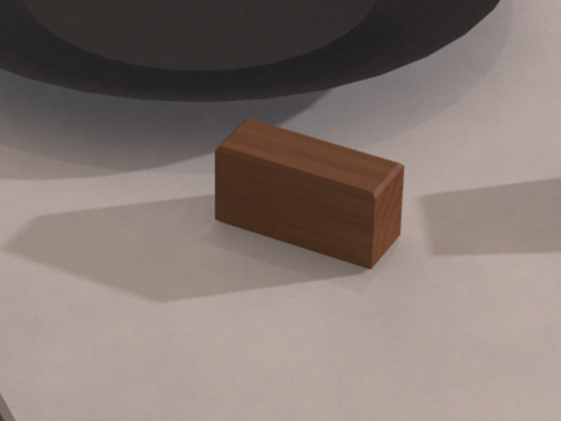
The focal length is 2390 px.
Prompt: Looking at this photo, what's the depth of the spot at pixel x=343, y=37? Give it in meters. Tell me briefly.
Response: Roughly 0.774 metres from the viewpoint.

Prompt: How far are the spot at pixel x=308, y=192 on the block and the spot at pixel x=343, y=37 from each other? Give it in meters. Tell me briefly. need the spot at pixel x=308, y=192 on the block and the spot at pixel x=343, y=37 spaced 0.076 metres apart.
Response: About 0.114 metres.

